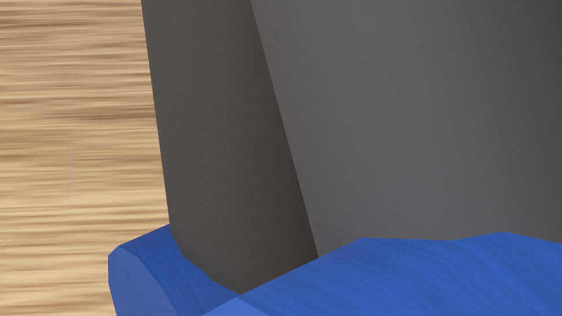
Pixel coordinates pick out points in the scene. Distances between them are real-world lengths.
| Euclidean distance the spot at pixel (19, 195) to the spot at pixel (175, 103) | 34.6 cm |
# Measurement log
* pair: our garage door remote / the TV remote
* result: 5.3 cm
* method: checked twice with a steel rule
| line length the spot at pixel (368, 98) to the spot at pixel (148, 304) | 27.8 cm |
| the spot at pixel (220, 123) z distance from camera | 39 cm |
